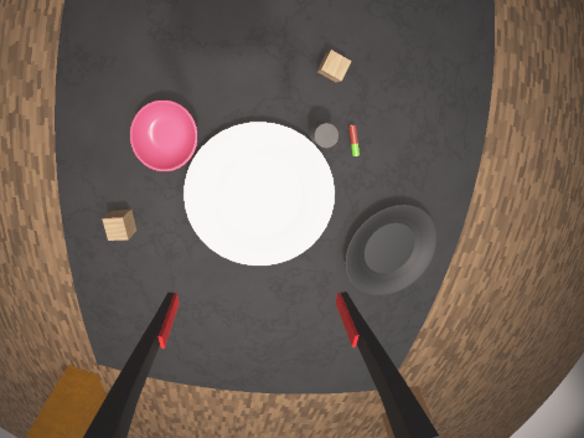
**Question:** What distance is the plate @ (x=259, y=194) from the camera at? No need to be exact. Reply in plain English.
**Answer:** Seen from the camera, the plate @ (x=259, y=194) lies at a depth of 17 in.

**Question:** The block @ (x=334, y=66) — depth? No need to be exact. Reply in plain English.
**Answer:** In camera coordinates, the block @ (x=334, y=66) has a depth of 13 in.

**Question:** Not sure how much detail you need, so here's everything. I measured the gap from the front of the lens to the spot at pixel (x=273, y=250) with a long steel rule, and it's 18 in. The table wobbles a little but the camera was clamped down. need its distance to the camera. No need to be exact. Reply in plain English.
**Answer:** The spot at pixel (x=273, y=250) sits 18 in from the camera.

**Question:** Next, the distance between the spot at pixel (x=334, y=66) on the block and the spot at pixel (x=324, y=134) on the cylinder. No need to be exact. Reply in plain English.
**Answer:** As the crow flies, the spot at pixel (x=334, y=66) on the block to the spot at pixel (x=324, y=134) on the cylinder is 4 in.

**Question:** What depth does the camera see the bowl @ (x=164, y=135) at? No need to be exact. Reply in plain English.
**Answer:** The bowl @ (x=164, y=135) is at a depth of 15 in.

